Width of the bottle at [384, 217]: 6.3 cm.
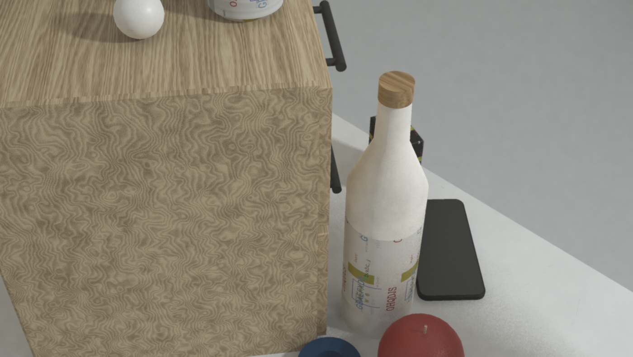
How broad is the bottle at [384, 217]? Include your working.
Physical size ≈ 6.3 cm (as stated)
Answer: 6.3 cm
